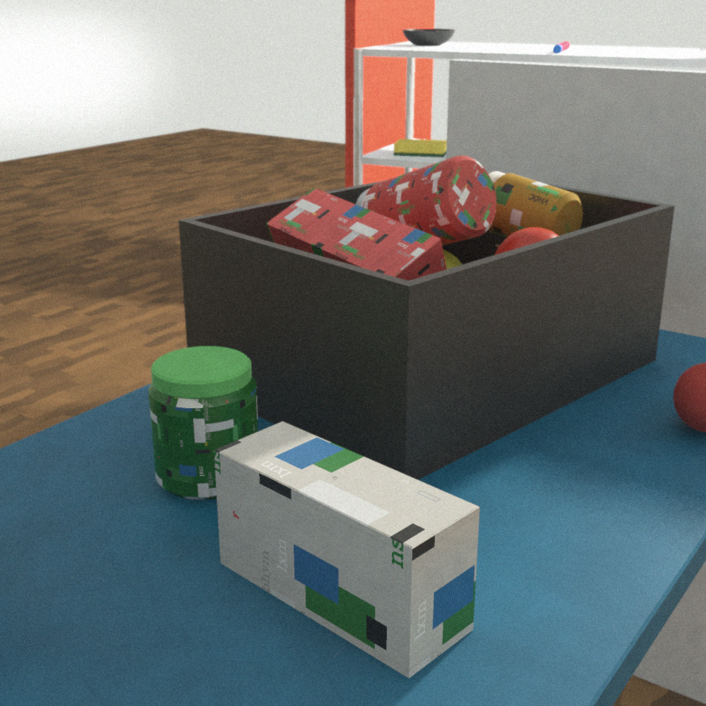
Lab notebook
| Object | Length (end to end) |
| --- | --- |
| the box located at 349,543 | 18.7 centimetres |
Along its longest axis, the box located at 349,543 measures 18.7 centimetres.
